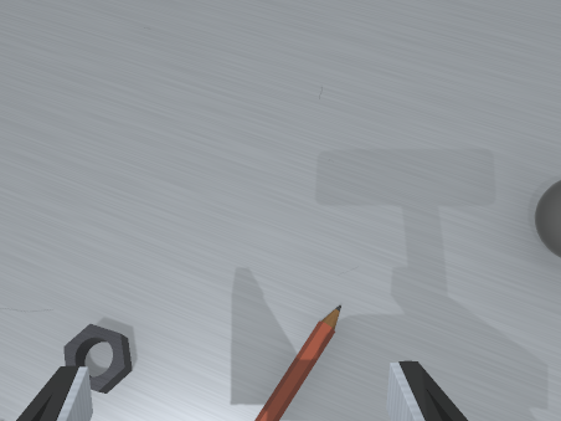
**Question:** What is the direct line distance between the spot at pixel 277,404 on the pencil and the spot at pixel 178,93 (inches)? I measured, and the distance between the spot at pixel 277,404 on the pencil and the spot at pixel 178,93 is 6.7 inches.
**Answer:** 6.7 inches

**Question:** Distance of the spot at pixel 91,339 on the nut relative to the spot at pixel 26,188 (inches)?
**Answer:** about 3.7 inches

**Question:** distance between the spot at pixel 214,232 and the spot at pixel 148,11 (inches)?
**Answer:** about 5.7 inches

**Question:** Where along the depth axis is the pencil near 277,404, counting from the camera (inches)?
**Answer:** about 9.8 inches

